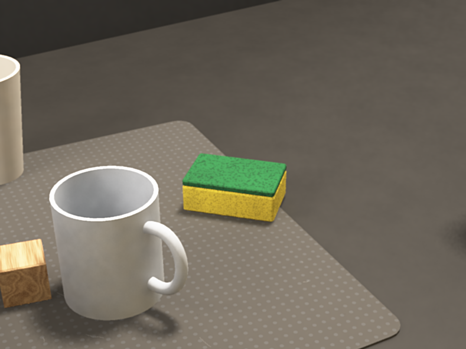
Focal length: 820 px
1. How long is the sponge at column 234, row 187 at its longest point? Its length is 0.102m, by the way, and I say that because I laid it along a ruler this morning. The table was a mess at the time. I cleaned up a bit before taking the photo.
0.102m
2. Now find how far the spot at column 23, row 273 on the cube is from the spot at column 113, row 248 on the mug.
approximately 0.088m
